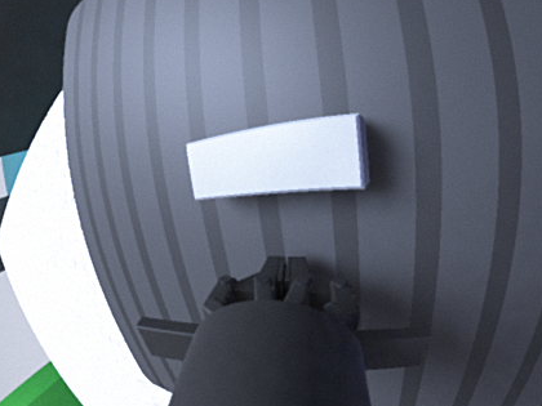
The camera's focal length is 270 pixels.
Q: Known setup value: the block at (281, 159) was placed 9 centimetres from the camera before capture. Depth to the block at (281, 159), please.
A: 9 centimetres.
